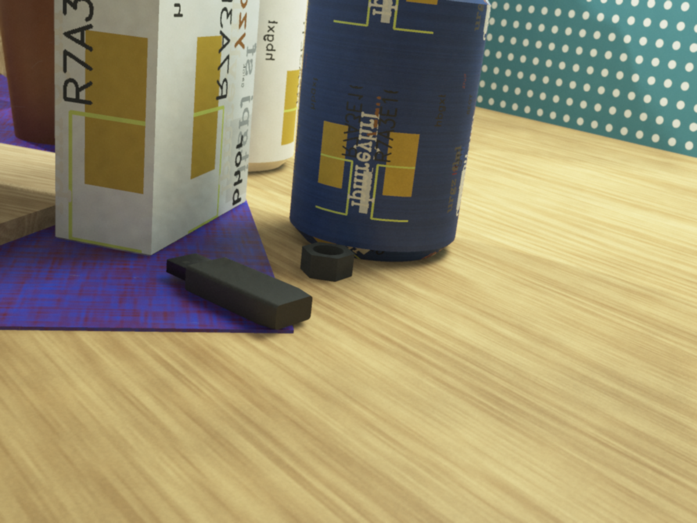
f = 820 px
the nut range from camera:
27.9 centimetres
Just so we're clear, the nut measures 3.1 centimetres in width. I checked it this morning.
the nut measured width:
3.1 centimetres
